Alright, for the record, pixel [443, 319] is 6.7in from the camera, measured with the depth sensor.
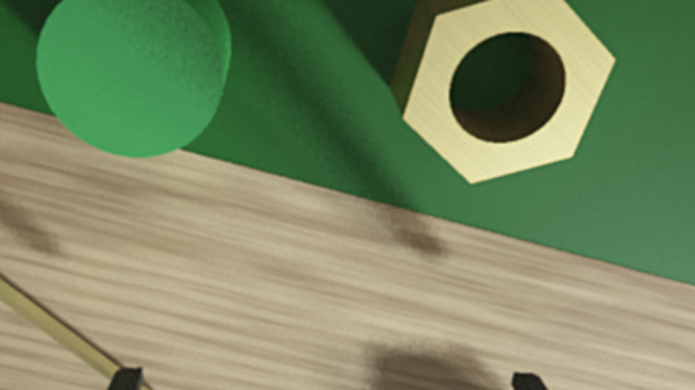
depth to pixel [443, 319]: 6.7in.
